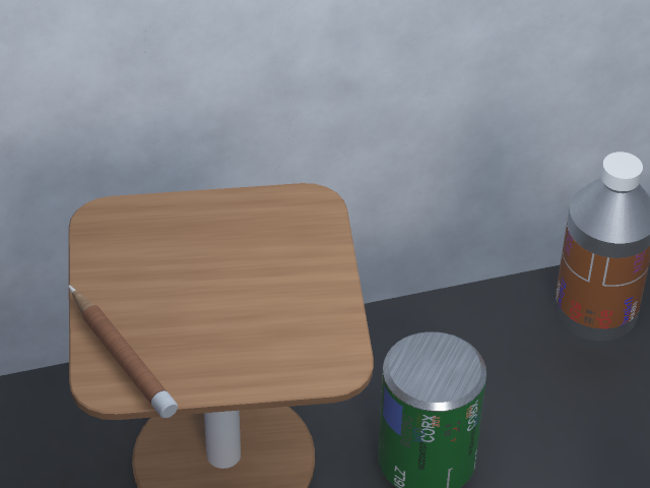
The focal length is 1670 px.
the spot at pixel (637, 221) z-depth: 127.6 centimeters.
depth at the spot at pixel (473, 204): 182.3 centimeters.
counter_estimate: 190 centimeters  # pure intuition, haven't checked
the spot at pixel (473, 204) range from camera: 182.3 centimeters.
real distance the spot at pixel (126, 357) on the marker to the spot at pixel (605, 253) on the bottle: 41 centimeters.
